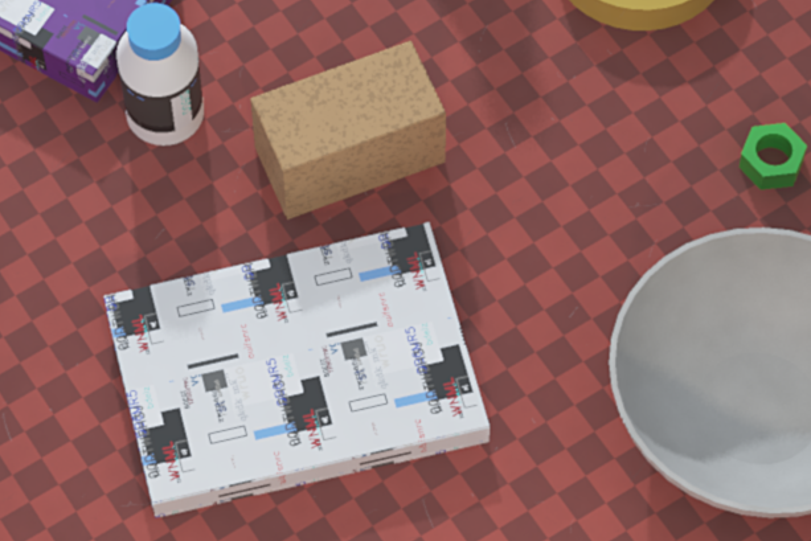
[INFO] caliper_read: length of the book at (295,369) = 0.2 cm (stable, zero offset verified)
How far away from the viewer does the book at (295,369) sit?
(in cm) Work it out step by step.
0.2 cm can't be right, so I'll go by the picture.
Physical size: about 18.8 cm
Endpoints: (130, 406), (461, 331)
Size in the image = sqrt((461 - 130)^2 + (406 - 331)^2) = 339 px
Focal length: about 3330 px
Distance from the camera = focal length * physical size / size in the image = 3330 * 18.8 / 339 = 184.7 cm
